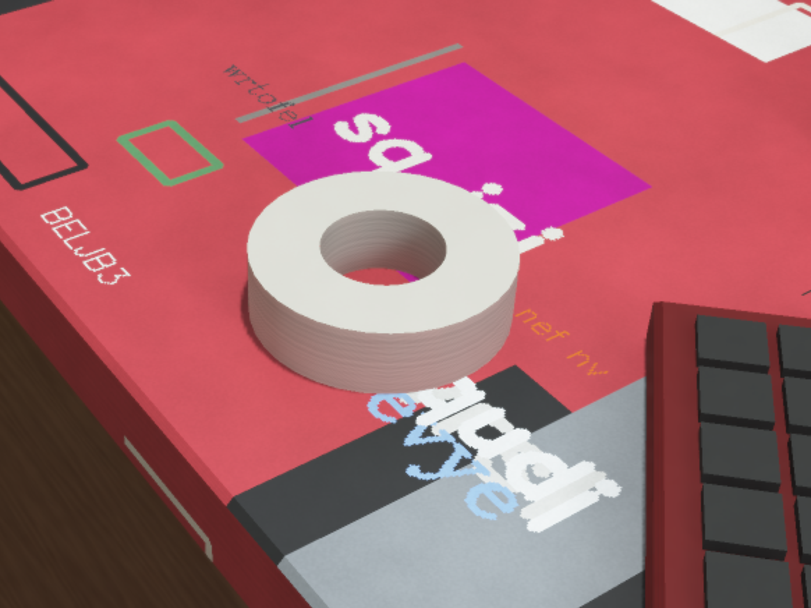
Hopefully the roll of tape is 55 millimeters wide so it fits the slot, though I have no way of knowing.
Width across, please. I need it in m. Somewhere near 0.065 metres.
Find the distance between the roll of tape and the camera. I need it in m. About 0.339 metres.
